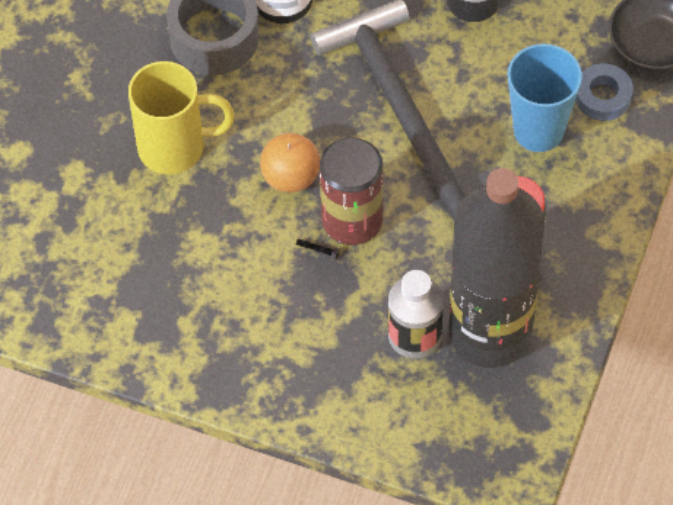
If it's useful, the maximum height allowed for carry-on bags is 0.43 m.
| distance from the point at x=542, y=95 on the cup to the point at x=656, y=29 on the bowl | 0.17 m. |
